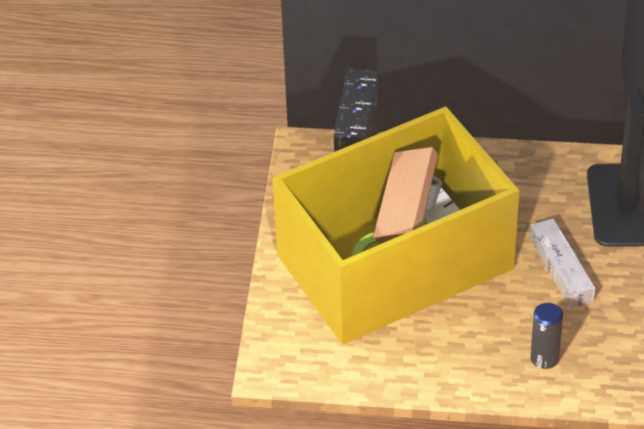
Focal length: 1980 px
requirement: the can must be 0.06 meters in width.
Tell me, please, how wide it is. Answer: 0.05 meters.
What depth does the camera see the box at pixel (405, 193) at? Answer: 3.71 meters.
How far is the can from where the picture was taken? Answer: 3.57 meters.
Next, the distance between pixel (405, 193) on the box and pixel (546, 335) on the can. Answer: 0.38 meters.
